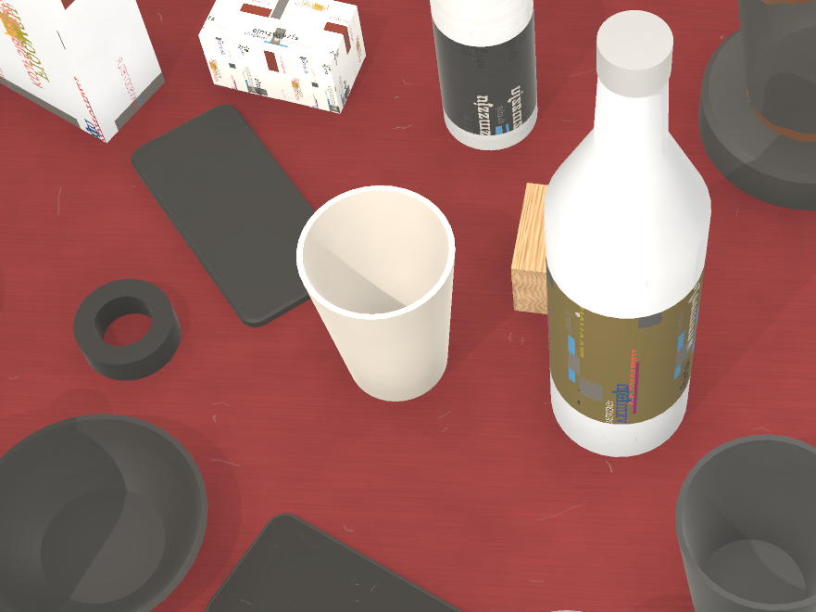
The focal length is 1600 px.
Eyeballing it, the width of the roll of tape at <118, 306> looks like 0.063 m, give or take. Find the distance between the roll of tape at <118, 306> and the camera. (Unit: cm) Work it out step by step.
Physical span: about 5.4 cm
Edges: (82, 352), (173, 307)
Span in pixels = sqrt((173 - 82)^2 + (352 - 307)^2) = 102 px
Depth = focal length * physical span / span in pixels = 1600 * 5.4 / 102 = 84.7 cm
